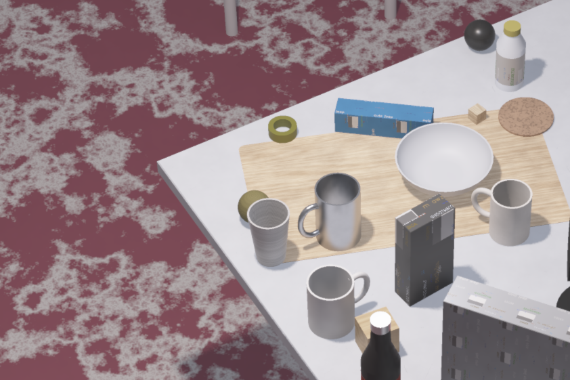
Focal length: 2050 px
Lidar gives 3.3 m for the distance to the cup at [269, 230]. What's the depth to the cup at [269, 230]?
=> 3.3 m.
